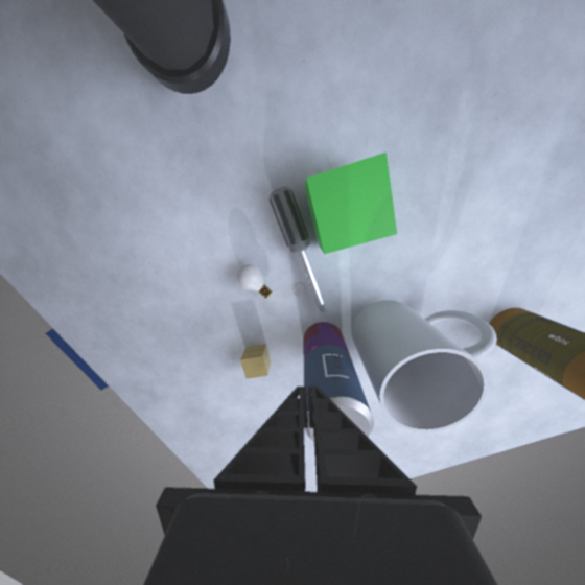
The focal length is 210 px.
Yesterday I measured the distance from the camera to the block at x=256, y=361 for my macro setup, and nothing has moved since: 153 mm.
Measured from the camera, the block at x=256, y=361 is 153 mm away.
